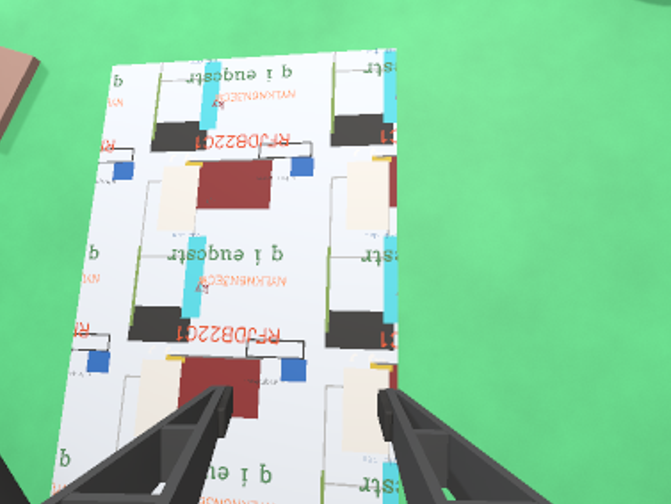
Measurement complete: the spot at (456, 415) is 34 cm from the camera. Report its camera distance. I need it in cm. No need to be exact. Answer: 34 cm
